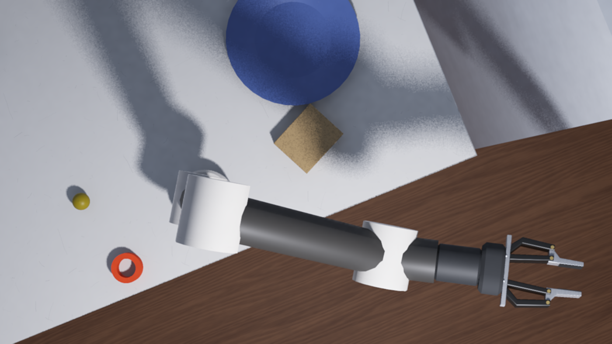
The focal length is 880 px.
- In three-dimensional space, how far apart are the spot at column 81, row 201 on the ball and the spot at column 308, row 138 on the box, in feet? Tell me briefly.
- approx 1.3ft
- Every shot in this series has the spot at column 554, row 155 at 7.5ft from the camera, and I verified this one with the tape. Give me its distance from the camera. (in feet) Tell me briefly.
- From what you told me, 7.5ft.
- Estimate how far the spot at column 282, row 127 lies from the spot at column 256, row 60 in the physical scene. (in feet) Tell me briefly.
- Straight line: 0.4ft.
